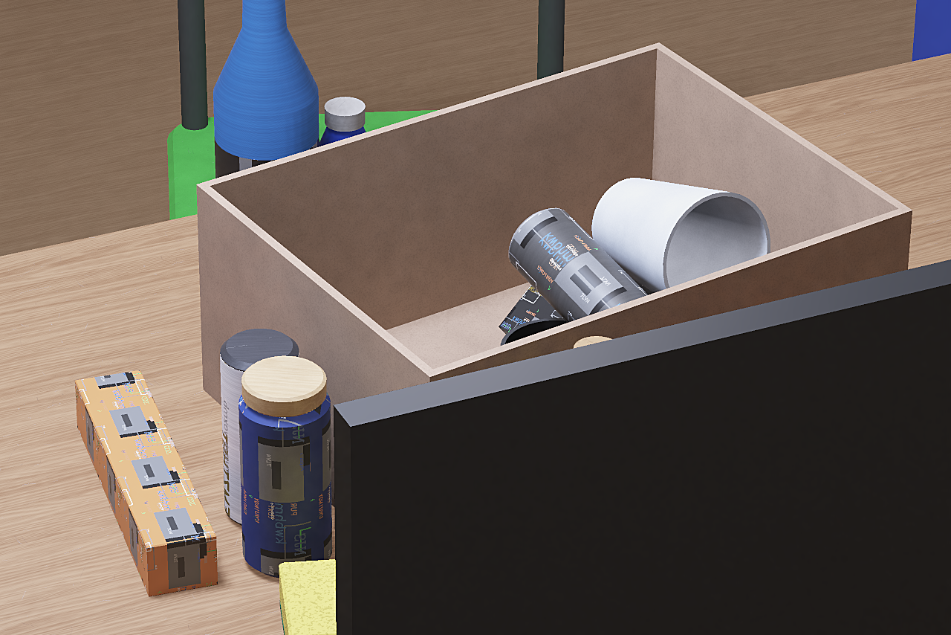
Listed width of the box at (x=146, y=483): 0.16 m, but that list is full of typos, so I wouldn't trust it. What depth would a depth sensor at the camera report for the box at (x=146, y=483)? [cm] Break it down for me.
True size ≈ 5.9 cm
Opposite edges: (108, 498), (184, 466)
Size in the image = √((184 − 108)² + (498 − 466)²) = 82 px
Focal length ≈ 3880 px
Depth = focal length × true size ÷ size in the image = 3880 × 5.9 ÷ 82 = 279.2 cm
